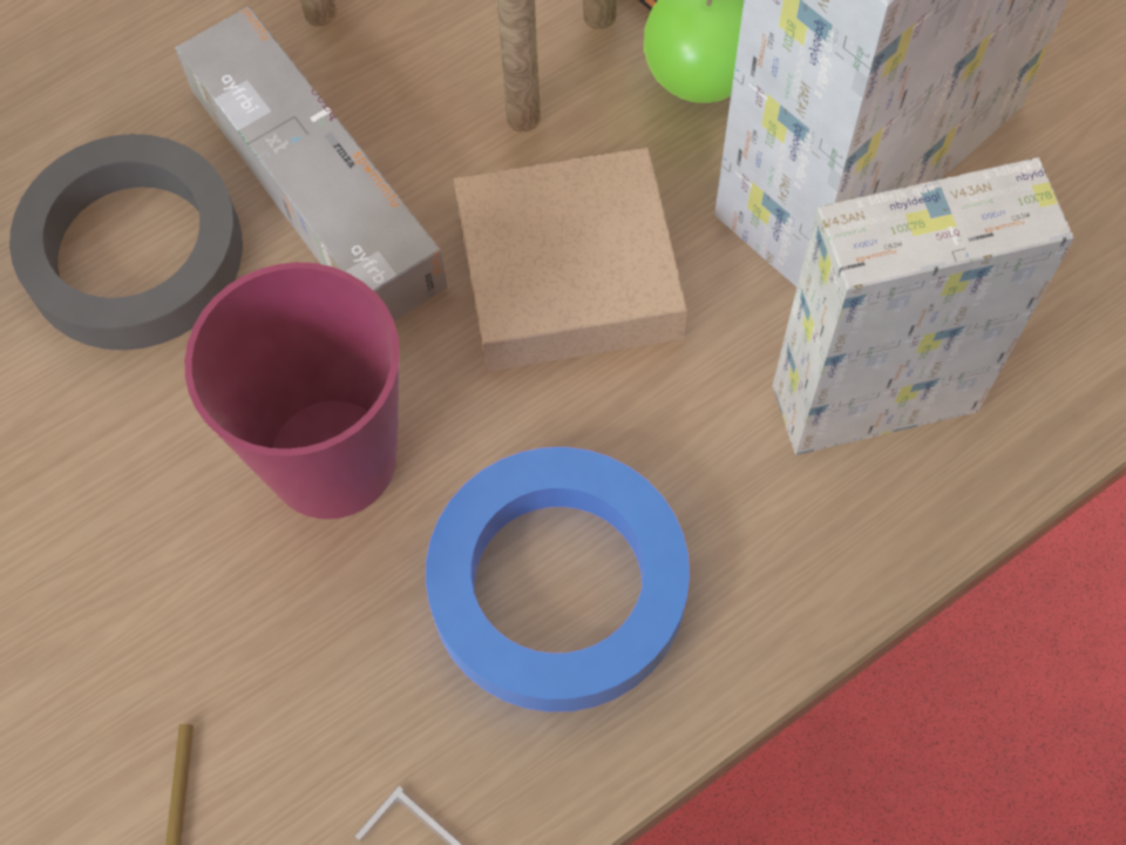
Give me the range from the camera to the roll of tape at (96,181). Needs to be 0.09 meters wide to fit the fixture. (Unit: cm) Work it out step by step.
Physical span ≈ 10.6 cm
Opposite edges: (22, 283), (232, 201)
Apparent span = √((232 − 22)² + (283 − 201)²) = 225 px
Focal length ≈ 1590 px
Depth = focal length × physical span / apparent span = 1590 × 10.6 / 225 = 74.9 cm
